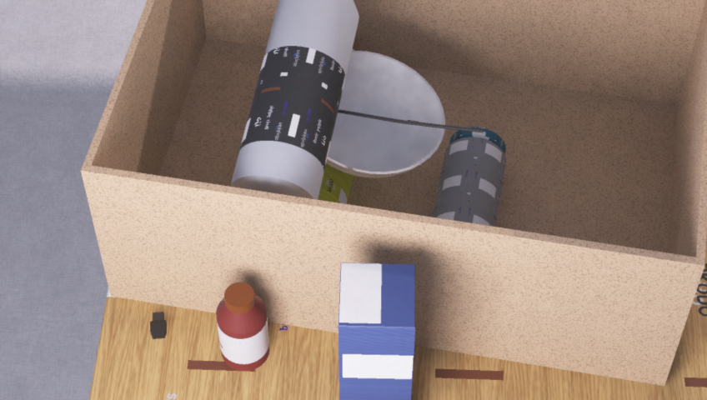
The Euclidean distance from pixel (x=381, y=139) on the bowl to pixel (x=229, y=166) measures 0.19 m.
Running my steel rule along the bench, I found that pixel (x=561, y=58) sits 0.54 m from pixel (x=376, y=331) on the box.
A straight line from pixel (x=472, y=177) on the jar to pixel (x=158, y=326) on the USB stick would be 0.38 m long.
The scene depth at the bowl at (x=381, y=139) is 1.63 m.
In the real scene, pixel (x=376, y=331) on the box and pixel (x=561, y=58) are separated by 0.54 m, point to point.
